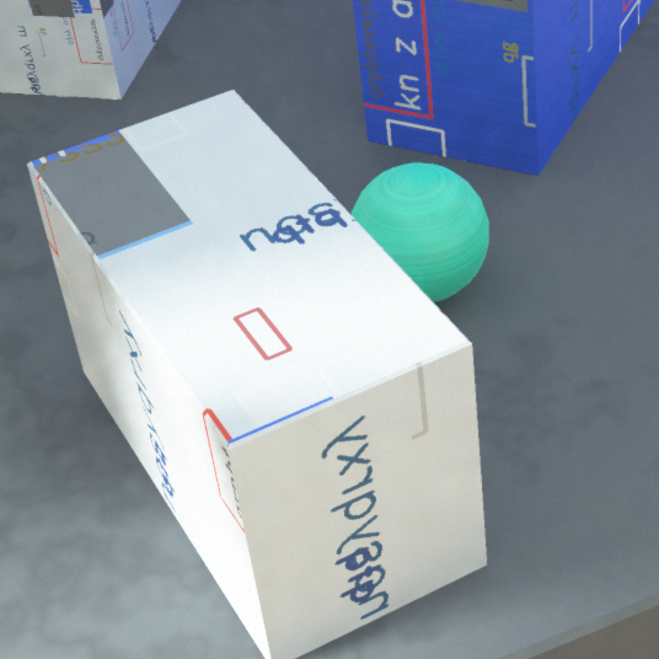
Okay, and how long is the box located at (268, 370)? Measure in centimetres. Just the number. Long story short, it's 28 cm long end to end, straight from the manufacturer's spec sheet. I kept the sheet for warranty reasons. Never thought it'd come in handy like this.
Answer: 28
